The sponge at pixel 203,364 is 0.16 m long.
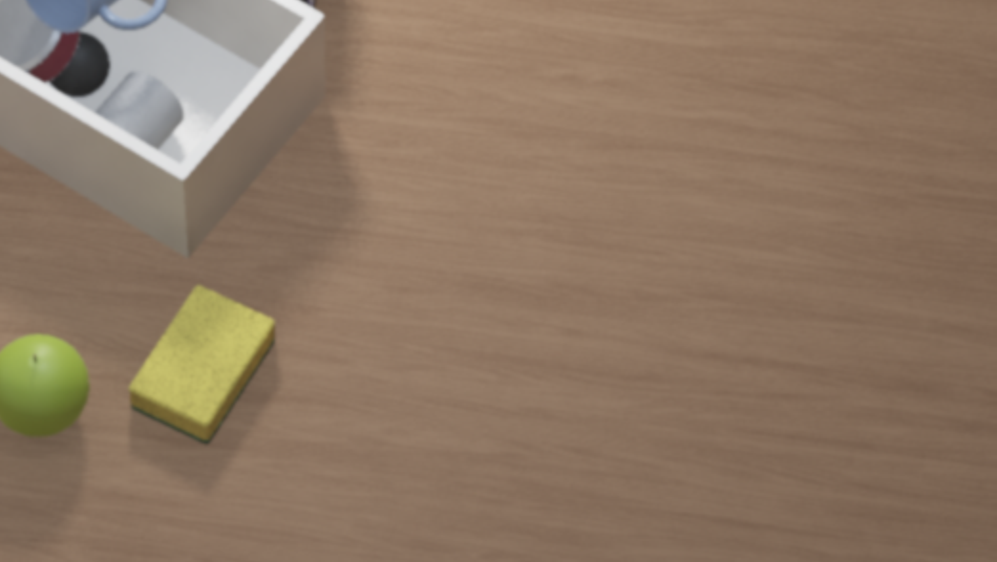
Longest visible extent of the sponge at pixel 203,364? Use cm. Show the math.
Actual size = 16.0 cm, as given
Answer: 16.0 cm
